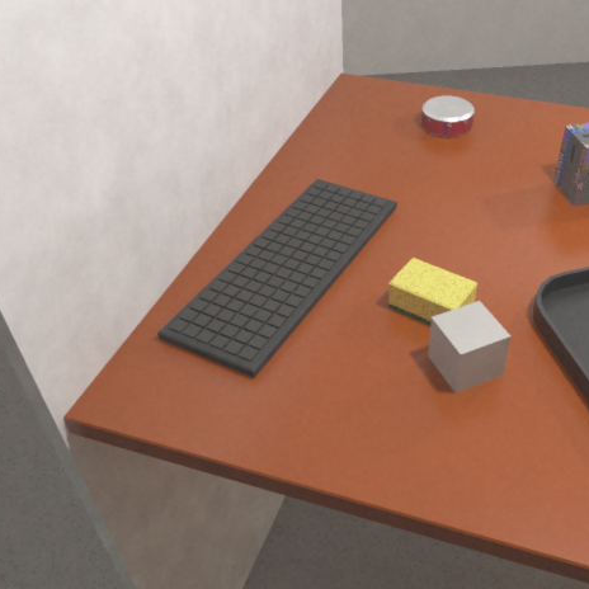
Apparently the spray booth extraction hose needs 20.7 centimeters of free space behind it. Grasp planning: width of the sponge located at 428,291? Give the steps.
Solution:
Depth: about 79.7 cm
Endpoints: (392, 280), (461, 306)
Apparent span = sqrt((461 - 392)^2 + (306 - 280)^2) = 74 px
Focal length: about 700 px
Actual span = depth * apparent span / focal length = 79.7 * 74 / 700 = 8.4 cm
